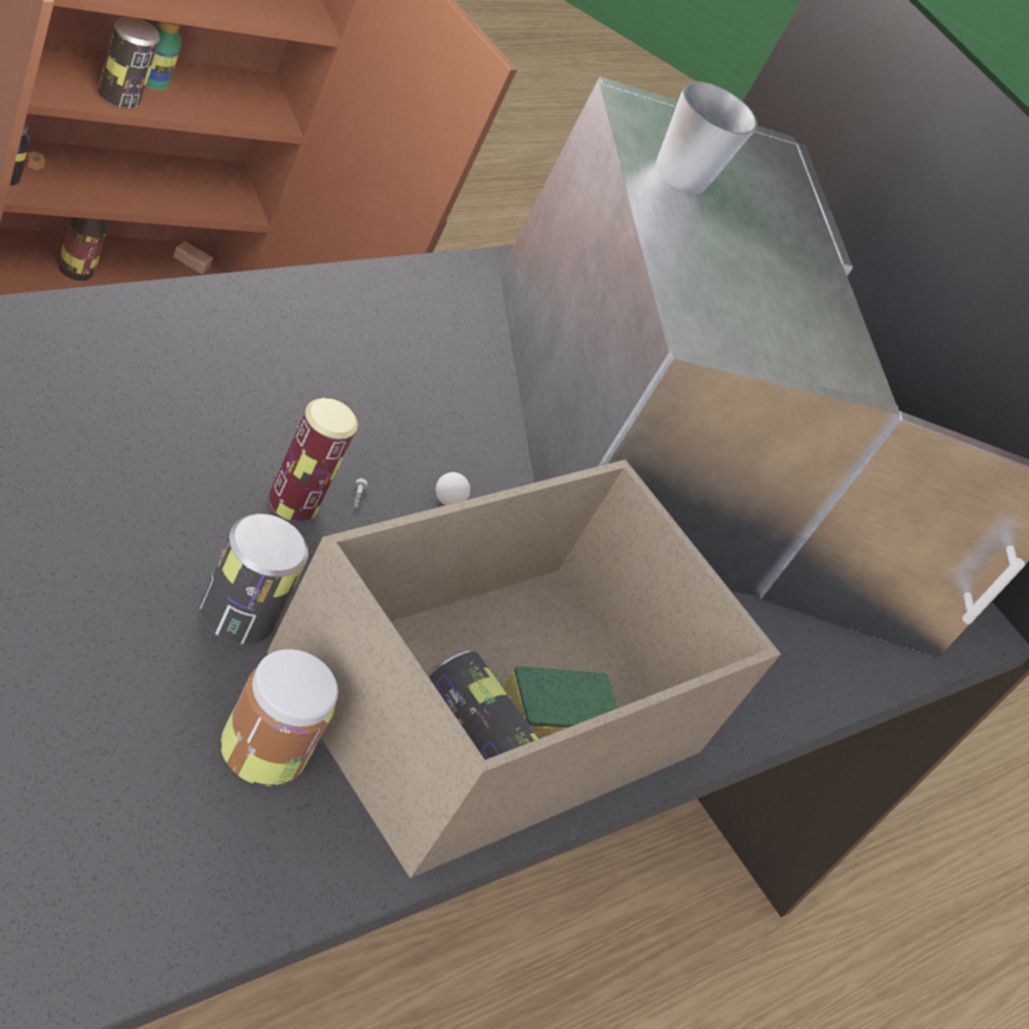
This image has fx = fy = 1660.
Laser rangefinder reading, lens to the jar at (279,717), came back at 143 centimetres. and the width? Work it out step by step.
Distance from the camera ≈ 143.0 cm, as given
Endpoints: (239, 697), (319, 738)
Size in the image = sqrt((319 - 239)^2 + (738 - 697)^2) = 90 px
Real size = distance from the camera * size in the image / focal length = 143.0 * 90 / 1660 = 7.8 cm
